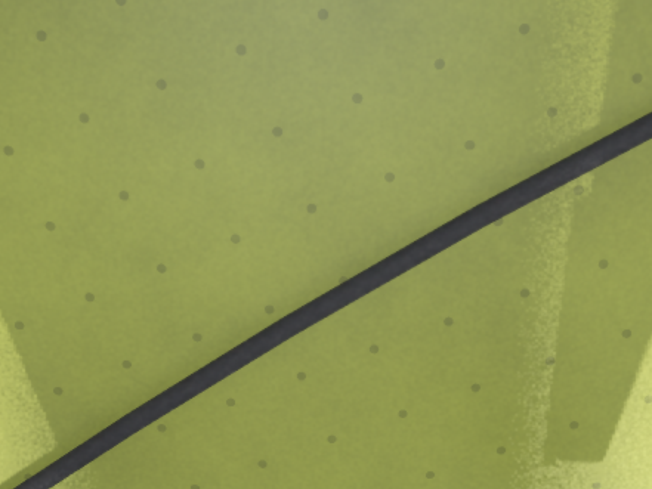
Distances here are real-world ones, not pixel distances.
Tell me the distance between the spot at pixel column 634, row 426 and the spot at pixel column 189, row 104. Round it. 3 inches
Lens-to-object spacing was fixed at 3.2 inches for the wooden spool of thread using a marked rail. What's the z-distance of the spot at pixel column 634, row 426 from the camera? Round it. 5 inches
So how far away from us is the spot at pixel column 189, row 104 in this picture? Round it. 4 inches
